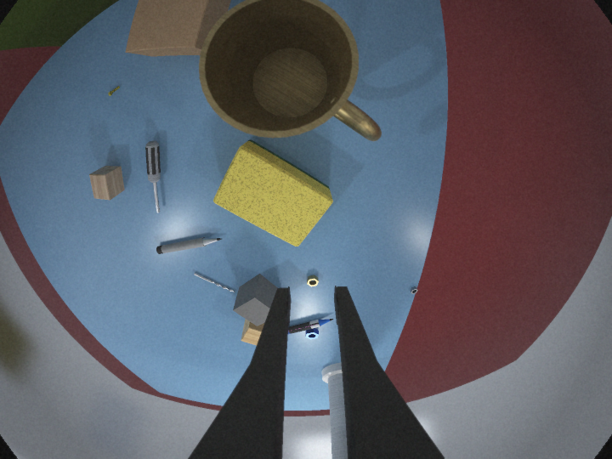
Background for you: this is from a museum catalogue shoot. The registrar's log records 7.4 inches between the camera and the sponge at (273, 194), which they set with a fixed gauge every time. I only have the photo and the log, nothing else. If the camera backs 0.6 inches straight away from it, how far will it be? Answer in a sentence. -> That would be 8 inches.
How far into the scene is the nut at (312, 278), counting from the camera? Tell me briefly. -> Depth: 10.8 inches.
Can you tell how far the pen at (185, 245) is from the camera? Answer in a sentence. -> The depth is 9.6 inches.
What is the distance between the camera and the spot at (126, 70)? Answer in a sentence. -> It's 5.6 inches away.
